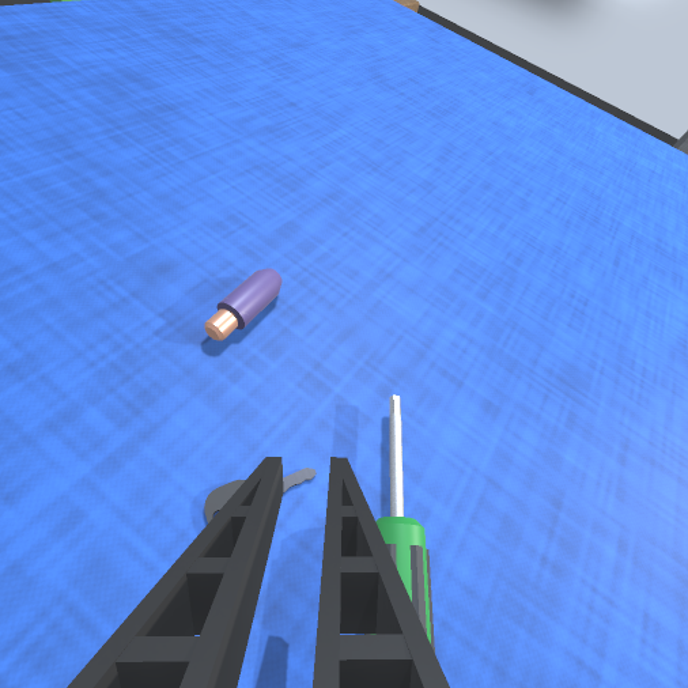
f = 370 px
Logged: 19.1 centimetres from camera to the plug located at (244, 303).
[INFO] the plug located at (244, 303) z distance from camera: 19.1 centimetres
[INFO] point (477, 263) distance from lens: 28 centimetres
